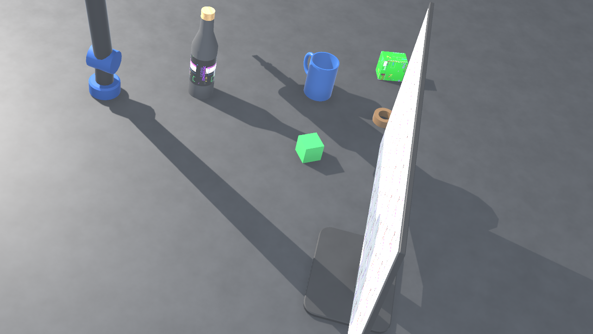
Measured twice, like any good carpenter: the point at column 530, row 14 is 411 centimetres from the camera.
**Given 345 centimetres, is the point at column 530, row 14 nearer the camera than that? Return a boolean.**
false

